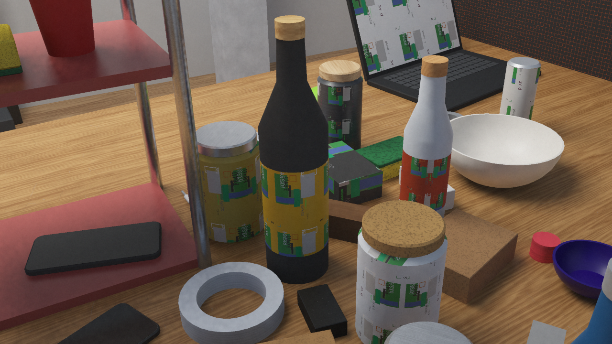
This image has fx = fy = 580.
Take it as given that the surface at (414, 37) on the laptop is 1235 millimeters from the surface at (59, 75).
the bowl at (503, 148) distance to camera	1249 millimeters
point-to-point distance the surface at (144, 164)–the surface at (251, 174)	411 millimeters
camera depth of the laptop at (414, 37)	1762 millimeters
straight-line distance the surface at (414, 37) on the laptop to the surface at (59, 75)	1235 millimeters
